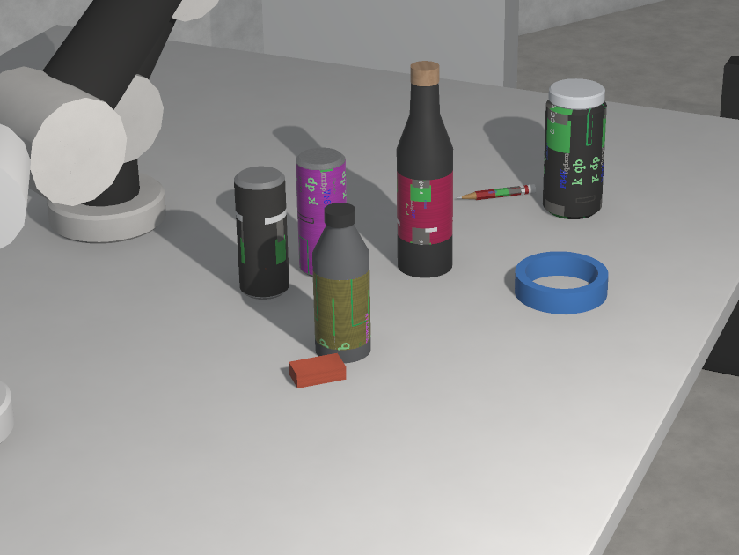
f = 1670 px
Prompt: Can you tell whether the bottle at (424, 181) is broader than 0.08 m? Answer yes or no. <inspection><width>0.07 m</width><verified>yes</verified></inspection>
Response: No

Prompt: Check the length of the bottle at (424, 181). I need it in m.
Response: 0.28 m

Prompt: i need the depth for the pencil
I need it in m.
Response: 2.38 m

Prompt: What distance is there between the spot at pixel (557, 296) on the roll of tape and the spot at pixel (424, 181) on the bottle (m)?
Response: 0.22 m

